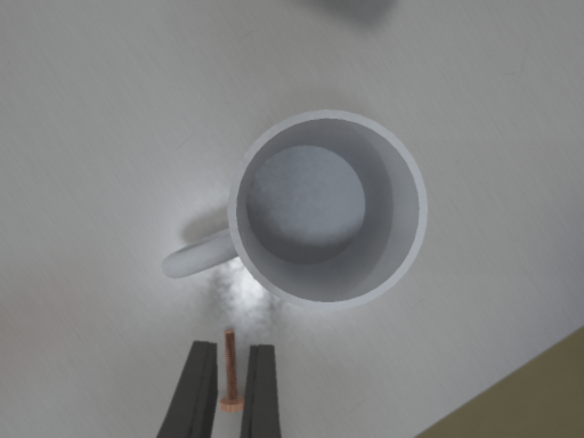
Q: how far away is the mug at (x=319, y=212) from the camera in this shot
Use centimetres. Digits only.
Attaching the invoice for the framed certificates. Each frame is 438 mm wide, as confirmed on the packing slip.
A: 29.9
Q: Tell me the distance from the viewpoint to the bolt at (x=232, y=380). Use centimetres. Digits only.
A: 29.6
